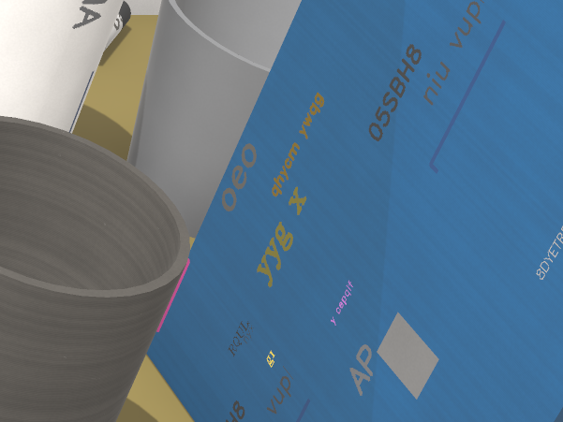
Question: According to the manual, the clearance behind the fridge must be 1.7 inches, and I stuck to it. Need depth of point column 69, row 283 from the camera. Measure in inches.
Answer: 20.5 inches

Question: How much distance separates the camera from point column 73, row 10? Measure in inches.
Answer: 23.5 inches

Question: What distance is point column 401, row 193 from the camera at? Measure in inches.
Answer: 19.3 inches

